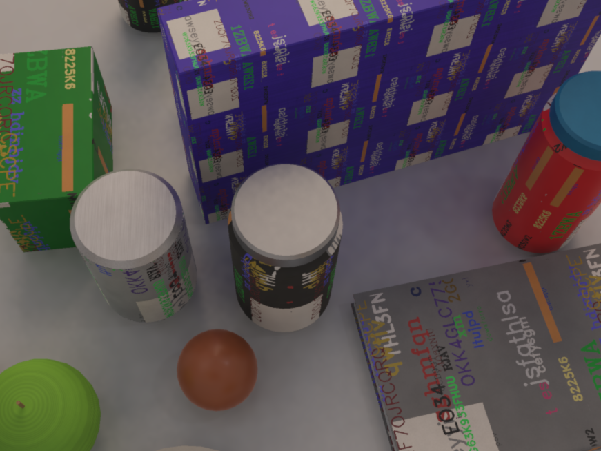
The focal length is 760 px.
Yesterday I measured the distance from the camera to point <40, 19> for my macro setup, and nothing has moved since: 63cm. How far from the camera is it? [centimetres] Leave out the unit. 63
